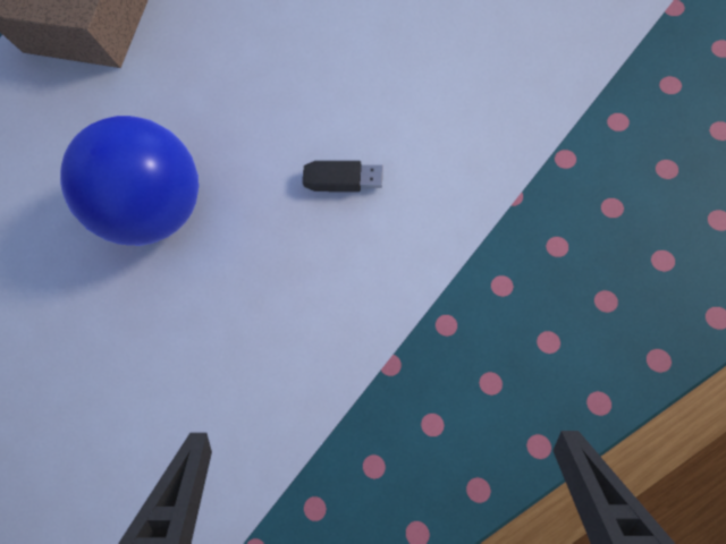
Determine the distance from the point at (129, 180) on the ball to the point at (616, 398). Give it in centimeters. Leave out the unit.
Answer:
24.9
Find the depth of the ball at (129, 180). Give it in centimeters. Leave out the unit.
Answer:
21.6
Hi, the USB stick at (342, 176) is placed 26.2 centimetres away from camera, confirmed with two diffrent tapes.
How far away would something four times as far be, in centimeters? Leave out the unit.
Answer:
104.8
